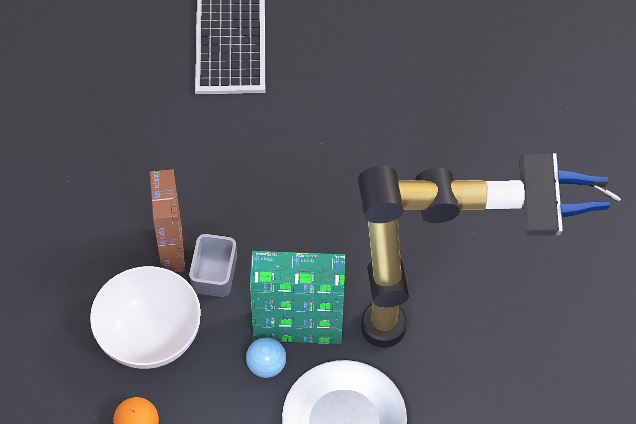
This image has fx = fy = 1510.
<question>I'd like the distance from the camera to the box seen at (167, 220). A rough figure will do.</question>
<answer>8 ft.</answer>
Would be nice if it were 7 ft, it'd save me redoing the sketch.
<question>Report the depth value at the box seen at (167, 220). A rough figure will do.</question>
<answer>8 ft.</answer>
